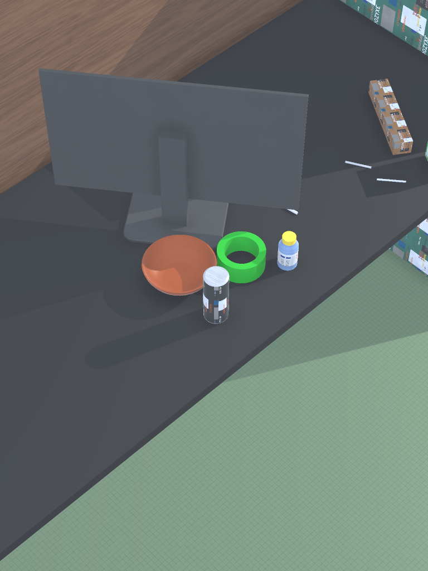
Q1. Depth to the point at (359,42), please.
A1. Along the camera's viewing axis, the point at (359,42) is 310 centimetres out.

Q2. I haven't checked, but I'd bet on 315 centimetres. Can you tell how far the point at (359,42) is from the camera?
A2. The distance from the camera to the point at (359,42) is 310 centimetres.

